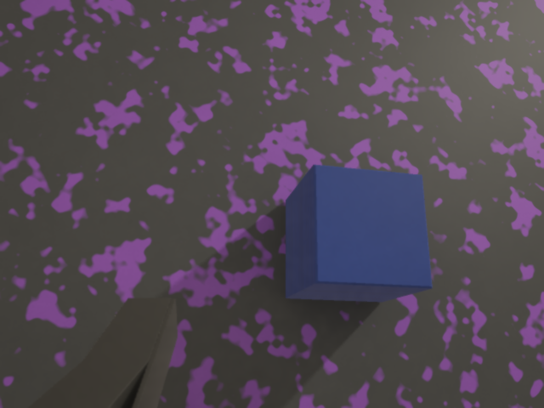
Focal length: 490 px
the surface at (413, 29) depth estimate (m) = 0.189
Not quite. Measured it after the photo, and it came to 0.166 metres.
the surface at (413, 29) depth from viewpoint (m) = 0.166
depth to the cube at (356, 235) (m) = 0.109
